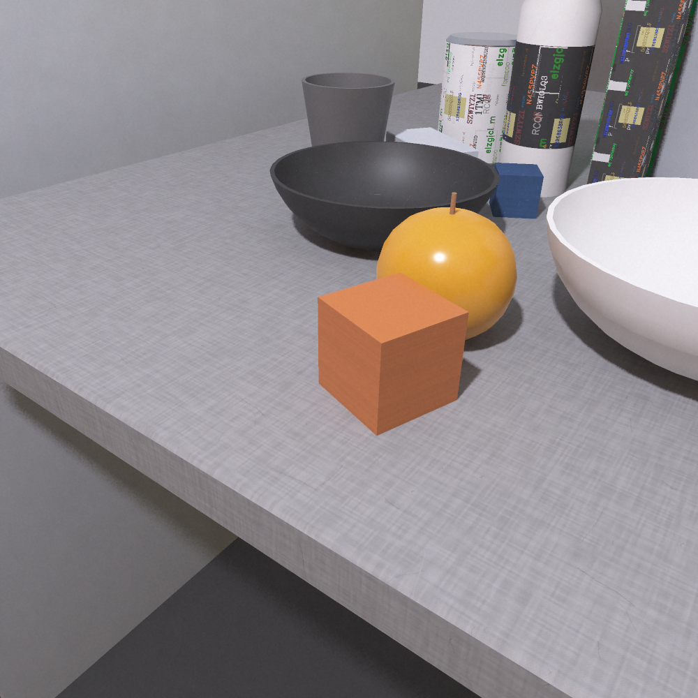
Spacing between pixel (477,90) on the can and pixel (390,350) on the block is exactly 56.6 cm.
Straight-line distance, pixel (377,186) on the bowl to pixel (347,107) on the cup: 9.8 cm.
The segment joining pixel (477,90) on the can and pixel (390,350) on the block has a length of 56.6 cm.
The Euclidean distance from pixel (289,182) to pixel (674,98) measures 45.2 cm.
